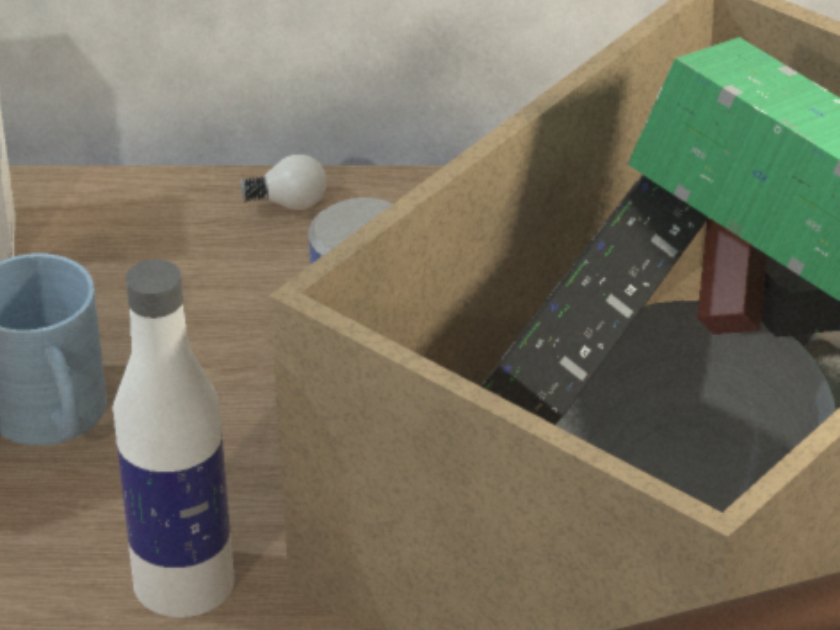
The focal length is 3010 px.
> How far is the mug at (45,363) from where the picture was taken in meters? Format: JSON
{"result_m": 1.84}
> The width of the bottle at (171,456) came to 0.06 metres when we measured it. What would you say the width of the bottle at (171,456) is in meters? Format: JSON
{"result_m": 0.06}
